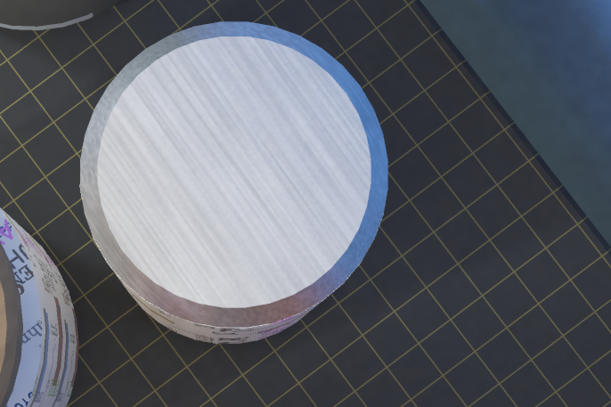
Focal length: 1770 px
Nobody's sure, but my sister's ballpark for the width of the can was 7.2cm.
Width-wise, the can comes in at 6.5cm.
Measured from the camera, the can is 37.5cm away.
